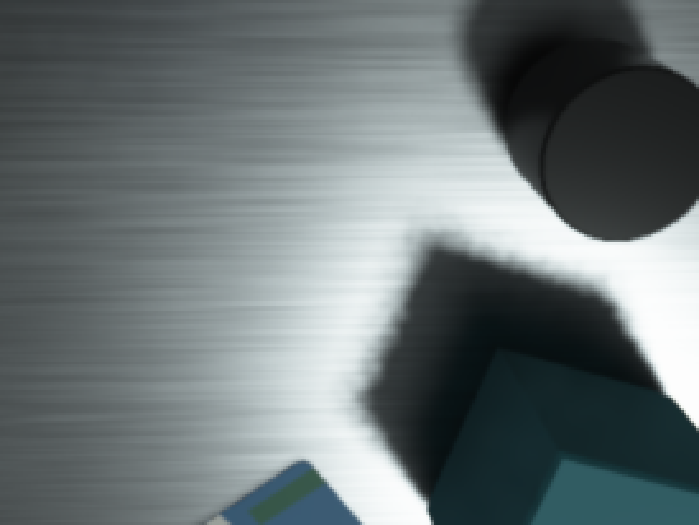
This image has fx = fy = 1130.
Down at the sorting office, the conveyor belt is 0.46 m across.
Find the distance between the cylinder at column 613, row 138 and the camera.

The camera is 0.259 m from the cylinder at column 613, row 138.

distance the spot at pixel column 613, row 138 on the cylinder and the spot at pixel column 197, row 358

It comes to 0.12 m.

